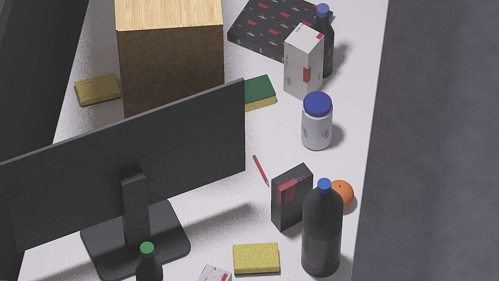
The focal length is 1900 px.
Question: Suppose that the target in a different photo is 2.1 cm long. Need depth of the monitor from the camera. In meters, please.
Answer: 4.08 metres

